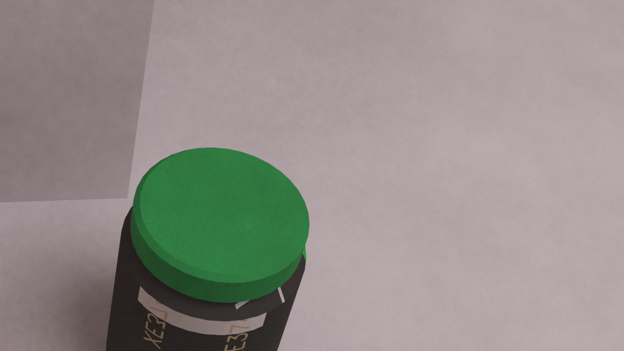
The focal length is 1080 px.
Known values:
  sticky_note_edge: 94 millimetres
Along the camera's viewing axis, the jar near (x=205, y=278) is 352 millimetres out.
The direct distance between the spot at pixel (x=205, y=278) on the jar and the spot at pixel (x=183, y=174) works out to 44 millimetres.
